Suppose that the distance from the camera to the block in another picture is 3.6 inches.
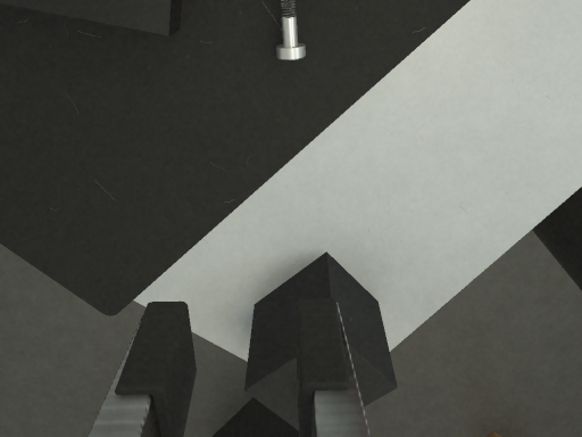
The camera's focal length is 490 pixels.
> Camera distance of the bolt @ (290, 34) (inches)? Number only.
12.3
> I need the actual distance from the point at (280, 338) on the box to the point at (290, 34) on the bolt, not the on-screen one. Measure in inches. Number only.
8.5
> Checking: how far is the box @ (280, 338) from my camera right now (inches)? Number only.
14.5
